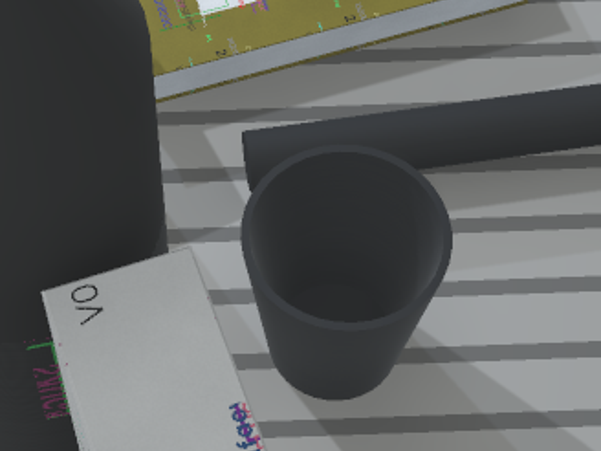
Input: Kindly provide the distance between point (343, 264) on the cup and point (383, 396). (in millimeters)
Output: About 52 mm, straight-line.
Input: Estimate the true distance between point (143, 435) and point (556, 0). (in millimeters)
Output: Close to 370 mm.
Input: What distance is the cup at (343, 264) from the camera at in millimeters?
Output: Roughly 615 mm.
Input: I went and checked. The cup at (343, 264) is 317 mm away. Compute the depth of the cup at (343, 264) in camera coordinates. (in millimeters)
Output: That's 317 mm.
